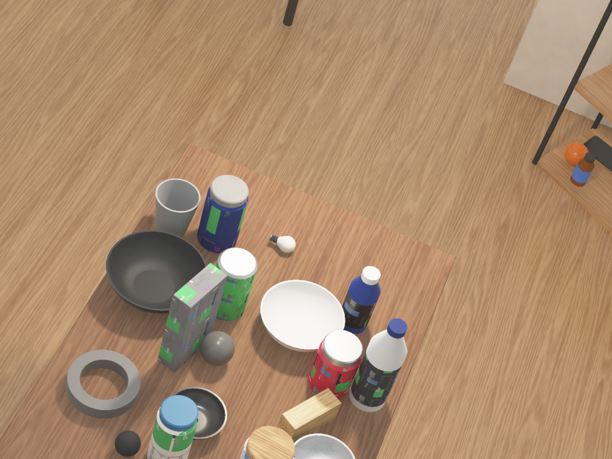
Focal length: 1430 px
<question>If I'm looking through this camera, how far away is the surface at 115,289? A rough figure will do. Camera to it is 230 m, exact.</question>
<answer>About 233 centimeters, going by the photo. Is 230 m a typo?</answer>
